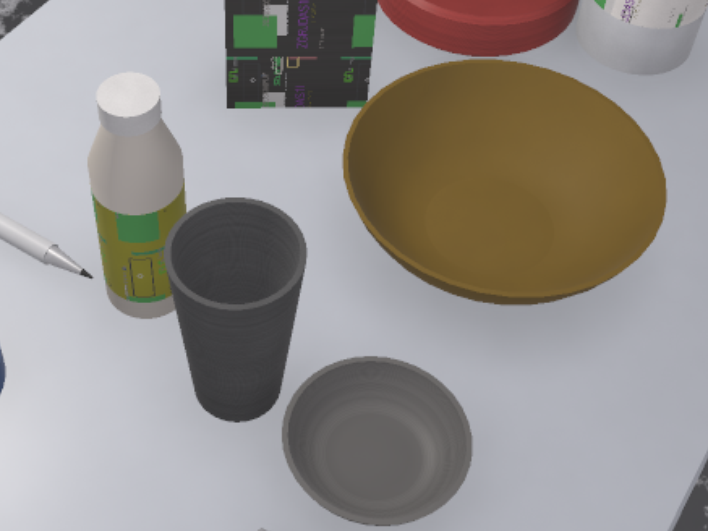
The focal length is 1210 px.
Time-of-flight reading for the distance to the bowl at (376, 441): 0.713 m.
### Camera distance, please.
0.713 m

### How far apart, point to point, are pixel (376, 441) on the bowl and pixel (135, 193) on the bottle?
0.201 m

